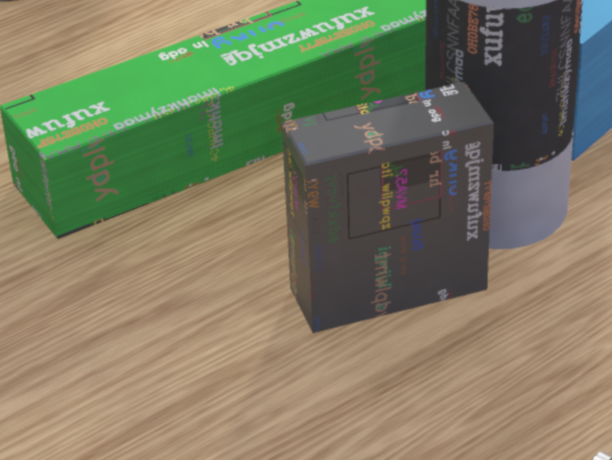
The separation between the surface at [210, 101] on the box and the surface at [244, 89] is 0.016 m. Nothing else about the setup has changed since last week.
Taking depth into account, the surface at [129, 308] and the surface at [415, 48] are 0.179 m apart.
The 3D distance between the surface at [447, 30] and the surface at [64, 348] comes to 0.186 m.
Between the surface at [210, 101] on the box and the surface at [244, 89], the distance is 0.016 m.
